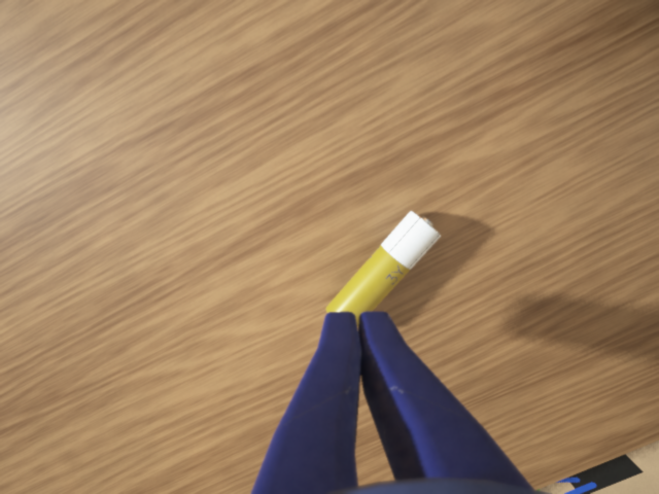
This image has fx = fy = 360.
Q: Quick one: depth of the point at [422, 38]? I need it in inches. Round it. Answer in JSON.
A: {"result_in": 5}
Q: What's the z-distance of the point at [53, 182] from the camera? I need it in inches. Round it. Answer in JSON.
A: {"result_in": 5}
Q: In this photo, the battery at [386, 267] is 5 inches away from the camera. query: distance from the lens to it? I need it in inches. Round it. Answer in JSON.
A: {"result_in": 5}
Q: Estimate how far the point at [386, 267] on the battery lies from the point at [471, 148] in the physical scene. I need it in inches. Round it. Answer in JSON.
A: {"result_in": 2}
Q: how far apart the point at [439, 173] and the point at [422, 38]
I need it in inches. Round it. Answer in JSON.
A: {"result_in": 2}
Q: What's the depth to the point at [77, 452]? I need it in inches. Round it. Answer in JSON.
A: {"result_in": 6}
